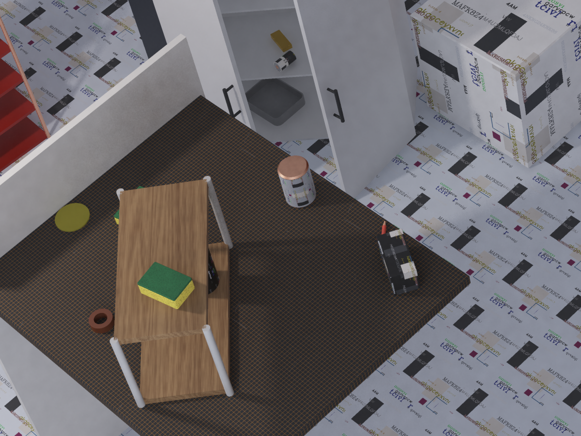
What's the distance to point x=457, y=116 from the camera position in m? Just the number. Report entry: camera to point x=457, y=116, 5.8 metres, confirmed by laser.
5.8

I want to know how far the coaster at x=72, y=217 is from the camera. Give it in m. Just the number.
4.7

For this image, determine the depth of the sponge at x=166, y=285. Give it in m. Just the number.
4.1

